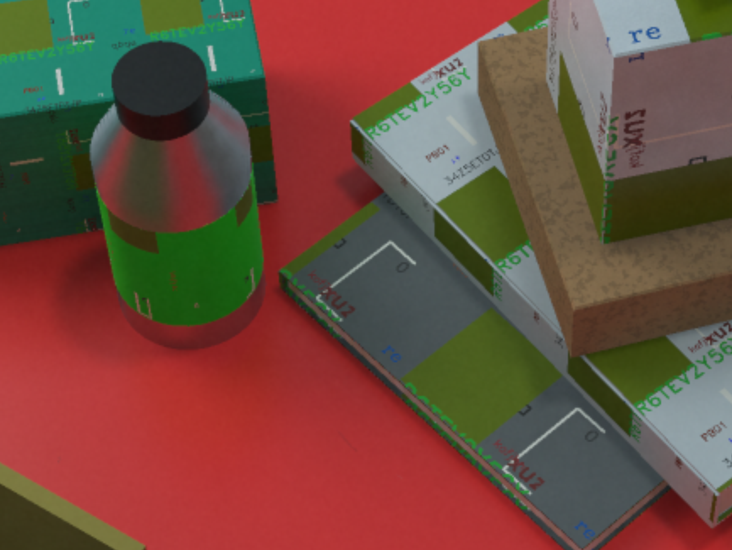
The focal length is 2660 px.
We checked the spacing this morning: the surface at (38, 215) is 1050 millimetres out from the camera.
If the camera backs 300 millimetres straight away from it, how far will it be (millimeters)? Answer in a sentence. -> That would be 1350 millimetres.
